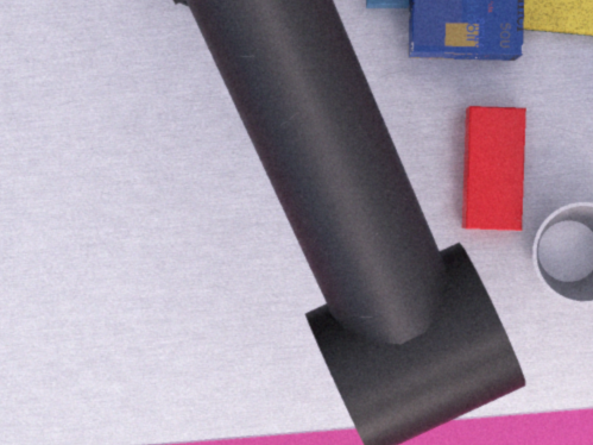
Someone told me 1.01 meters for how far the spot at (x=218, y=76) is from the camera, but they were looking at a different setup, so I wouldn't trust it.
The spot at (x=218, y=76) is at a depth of 1.83 meters.
